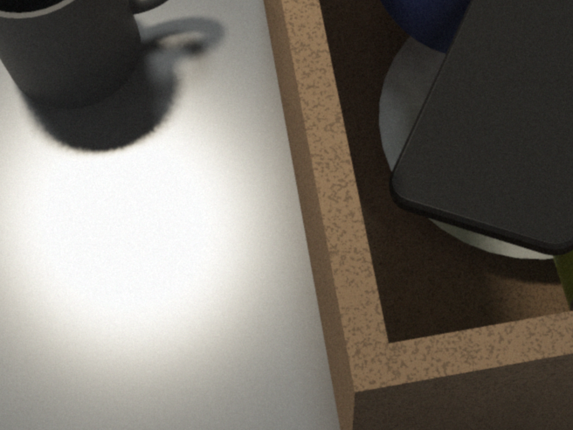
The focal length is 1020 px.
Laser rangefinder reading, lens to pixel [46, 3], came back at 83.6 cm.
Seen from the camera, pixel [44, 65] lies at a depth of 74.2 cm.
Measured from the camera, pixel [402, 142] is 75.5 cm away.
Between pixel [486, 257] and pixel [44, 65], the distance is 34.9 cm.
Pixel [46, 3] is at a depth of 83.6 cm.
